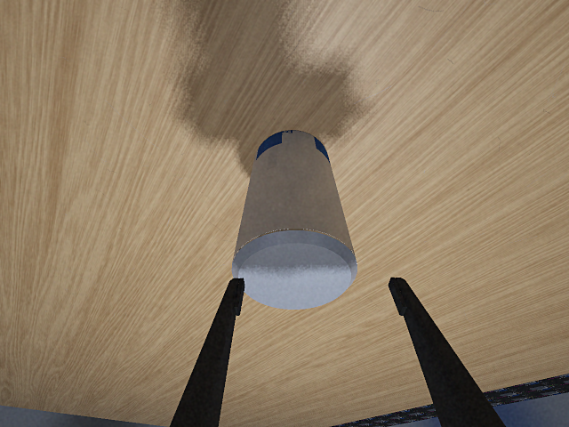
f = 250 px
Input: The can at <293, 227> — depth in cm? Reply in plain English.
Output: Maybe 11.1 cm.
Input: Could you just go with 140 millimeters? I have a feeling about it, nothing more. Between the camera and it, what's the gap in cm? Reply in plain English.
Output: The can at <293, 227> sits about 11.1 cm away.
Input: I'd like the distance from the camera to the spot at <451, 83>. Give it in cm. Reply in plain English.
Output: Somewhere near 17.7 cm.
